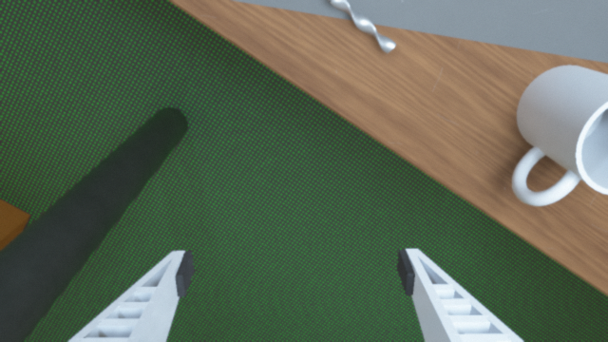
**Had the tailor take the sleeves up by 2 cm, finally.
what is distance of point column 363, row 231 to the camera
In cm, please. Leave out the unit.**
136.6

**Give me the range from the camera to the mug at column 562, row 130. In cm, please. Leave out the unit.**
31.4

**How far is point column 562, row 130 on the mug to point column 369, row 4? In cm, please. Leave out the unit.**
15.9

